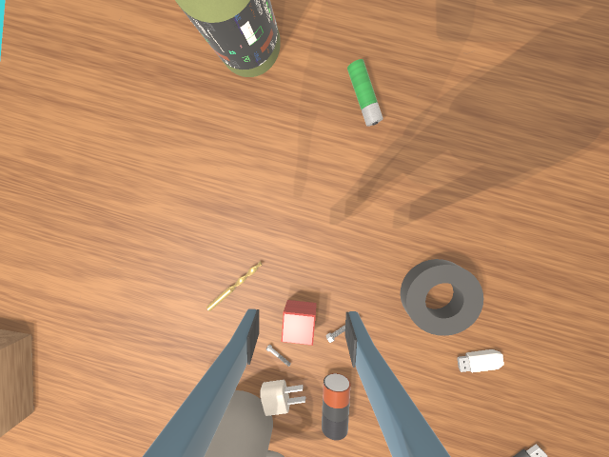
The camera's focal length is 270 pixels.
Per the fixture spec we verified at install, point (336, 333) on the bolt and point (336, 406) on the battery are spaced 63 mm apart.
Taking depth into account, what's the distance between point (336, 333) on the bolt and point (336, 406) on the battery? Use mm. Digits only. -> 63
